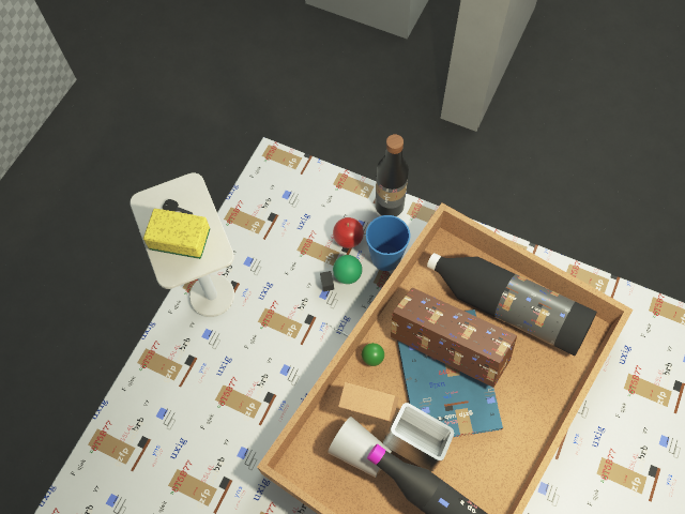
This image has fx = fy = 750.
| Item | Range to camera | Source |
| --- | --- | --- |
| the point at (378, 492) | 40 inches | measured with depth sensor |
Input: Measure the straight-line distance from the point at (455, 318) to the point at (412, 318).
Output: 2.4 inches
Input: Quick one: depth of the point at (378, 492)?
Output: It's 40 inches away.
